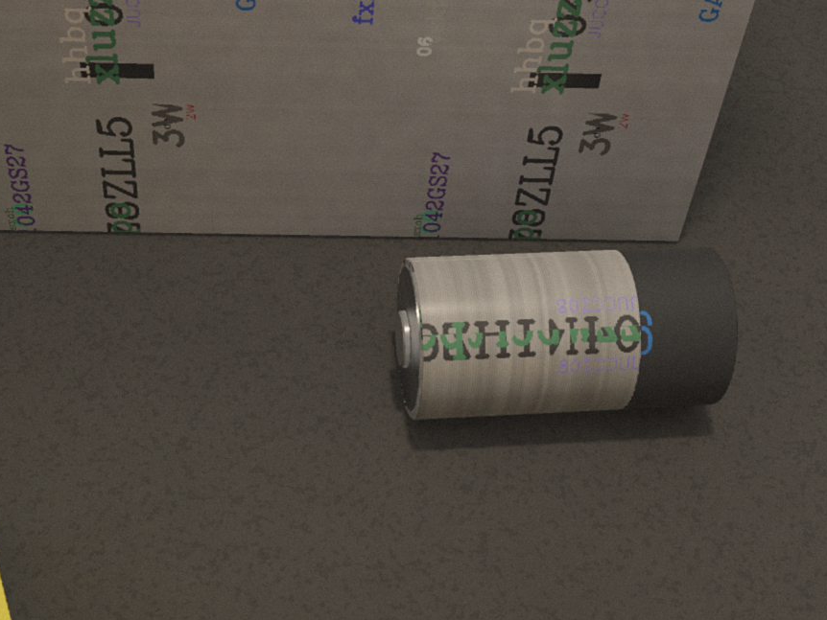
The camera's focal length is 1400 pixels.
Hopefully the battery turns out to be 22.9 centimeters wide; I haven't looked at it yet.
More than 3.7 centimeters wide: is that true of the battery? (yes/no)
no
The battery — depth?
21.4 centimeters
